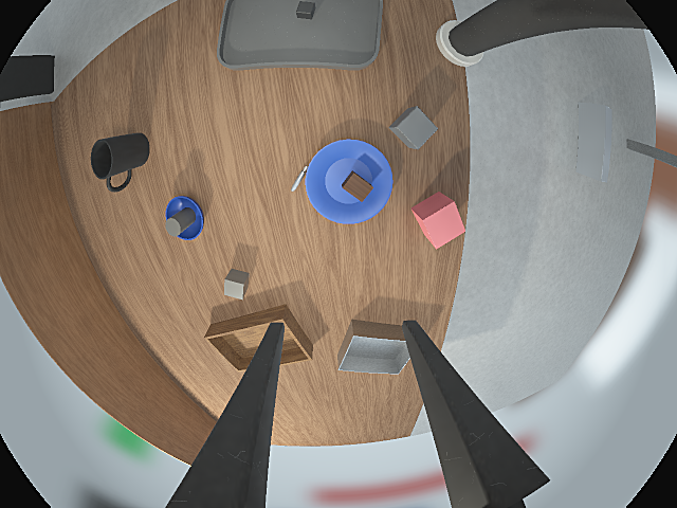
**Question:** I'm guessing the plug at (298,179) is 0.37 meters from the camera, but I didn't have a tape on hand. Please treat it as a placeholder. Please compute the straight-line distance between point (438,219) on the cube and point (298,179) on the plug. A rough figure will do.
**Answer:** 0.24 meters

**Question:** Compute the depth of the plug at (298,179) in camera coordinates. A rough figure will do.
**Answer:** 0.38 meters

